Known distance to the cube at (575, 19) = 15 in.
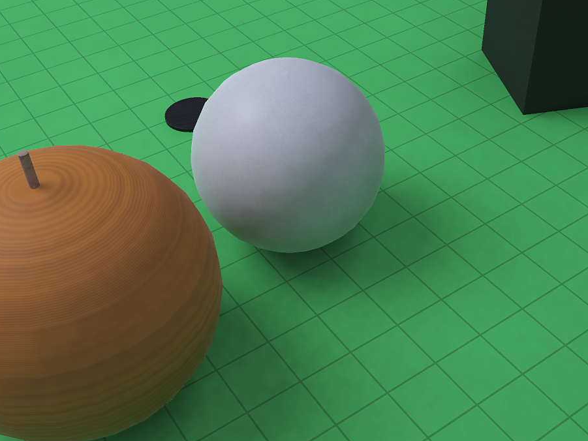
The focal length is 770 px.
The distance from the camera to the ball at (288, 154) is 11.5 in.
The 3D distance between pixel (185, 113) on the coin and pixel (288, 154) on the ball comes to 6.1 in.
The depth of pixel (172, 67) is 18.6 in.
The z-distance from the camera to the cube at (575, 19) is 15 in.
